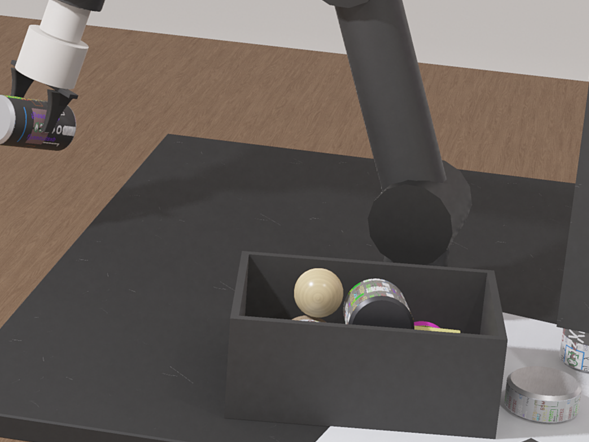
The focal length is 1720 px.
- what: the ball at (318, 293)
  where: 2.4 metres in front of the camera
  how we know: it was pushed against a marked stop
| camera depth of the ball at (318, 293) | 2.4 metres |
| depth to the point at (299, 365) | 2.3 metres |
